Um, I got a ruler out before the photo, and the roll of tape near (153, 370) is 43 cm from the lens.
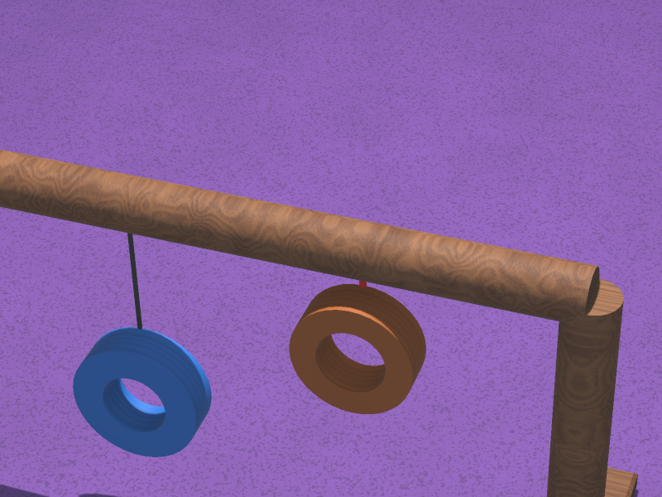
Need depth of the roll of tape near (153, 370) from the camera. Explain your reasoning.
Distance from the camera = 43.0 cm, as given
There's nothing to calculate: the depth is 43.0 cm.
